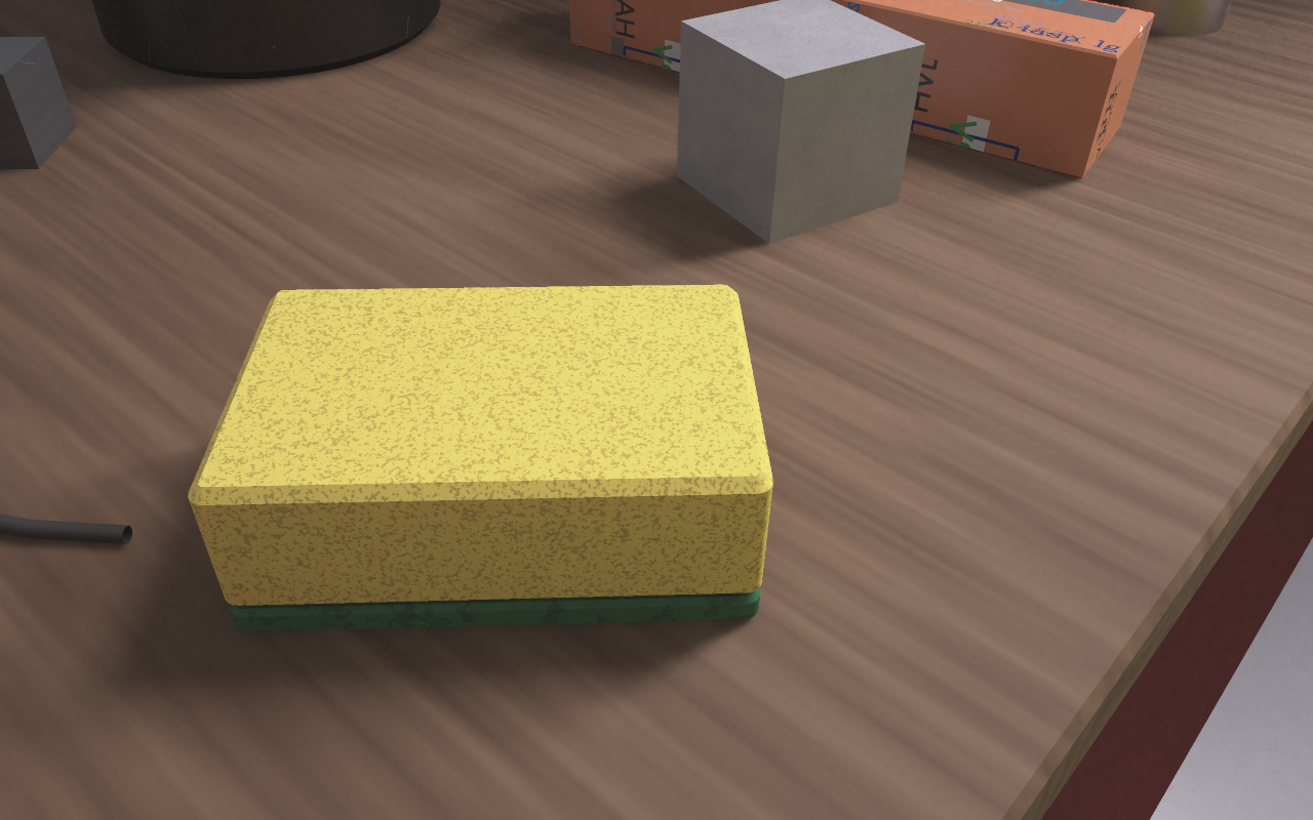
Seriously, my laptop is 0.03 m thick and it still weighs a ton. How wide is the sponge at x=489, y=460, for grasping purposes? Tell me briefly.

Looks like 0.091 m.

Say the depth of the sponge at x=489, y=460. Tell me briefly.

0.172 m or so.

